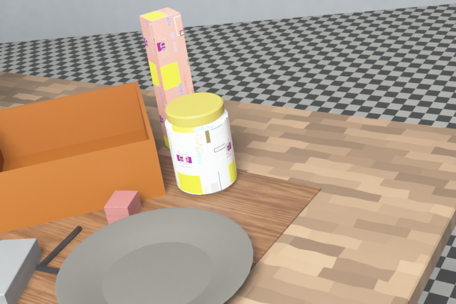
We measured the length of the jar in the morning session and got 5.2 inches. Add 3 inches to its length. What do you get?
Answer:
8.2 inches
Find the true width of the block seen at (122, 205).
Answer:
1.8 inches
